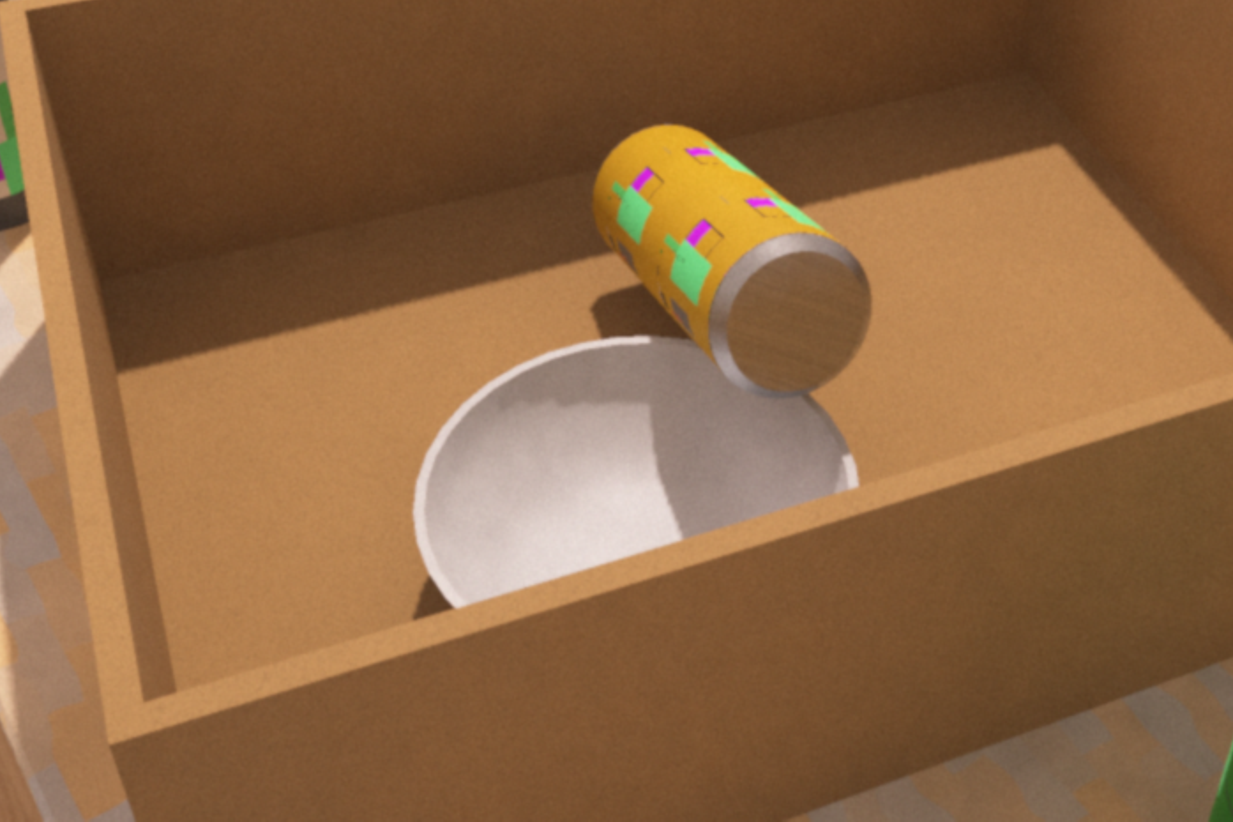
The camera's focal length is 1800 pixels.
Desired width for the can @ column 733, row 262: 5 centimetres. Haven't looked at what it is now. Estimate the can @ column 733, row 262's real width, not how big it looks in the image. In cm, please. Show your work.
Depth ≈ 55.9 cm
Opposite edges: (671, 315), (785, 201)
Size in the image = √((785 − 671)² + (315 − 201)²) = 161 px
True size = depth × size in the image ÷ focal length = 55.9 × 161 ÷ 1800 = 5.0 cm
